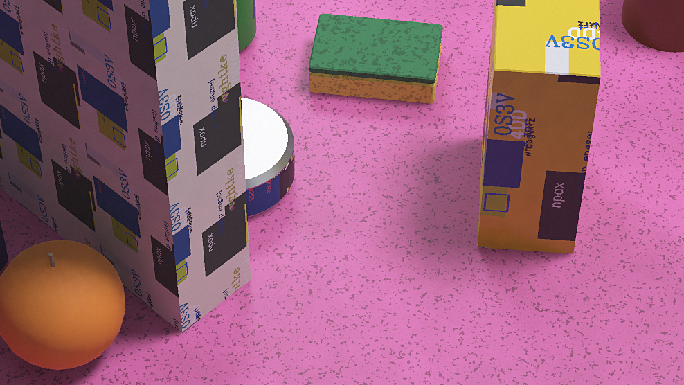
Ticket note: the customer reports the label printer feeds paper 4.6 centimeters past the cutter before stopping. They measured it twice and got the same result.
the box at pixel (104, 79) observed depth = 95 centimeters.
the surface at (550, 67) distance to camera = 99.7 centimeters.
